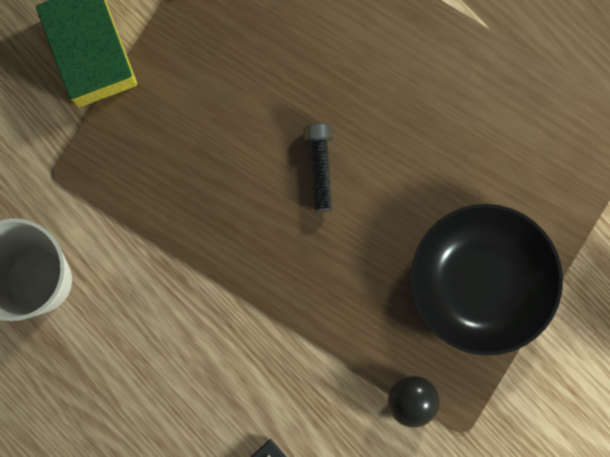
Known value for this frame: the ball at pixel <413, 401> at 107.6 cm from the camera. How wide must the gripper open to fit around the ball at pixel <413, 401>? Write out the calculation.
Depth = 107.6 cm (your figure)
Edge pixels: (395, 383), (432, 420)
Size in pixels = √((432 - 395)² + (420 - 383)²) = 52 px
Focal length ≈ 1320 px
Real size = depth × size in pixels / focal length = 107.6 × 52 / 1320 = 4.2 cm
